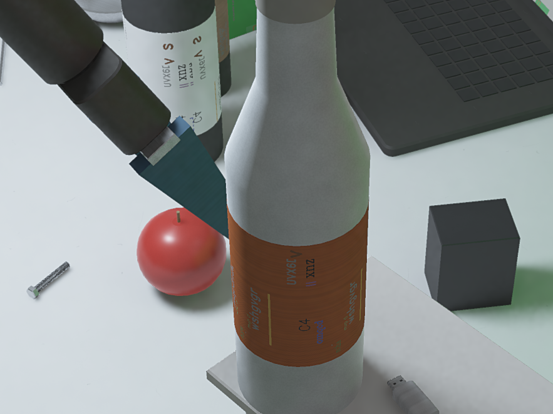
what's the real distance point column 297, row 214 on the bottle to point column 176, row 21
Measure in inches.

22.5 inches

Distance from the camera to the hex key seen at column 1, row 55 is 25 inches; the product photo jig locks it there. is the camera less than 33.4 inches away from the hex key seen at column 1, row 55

Yes

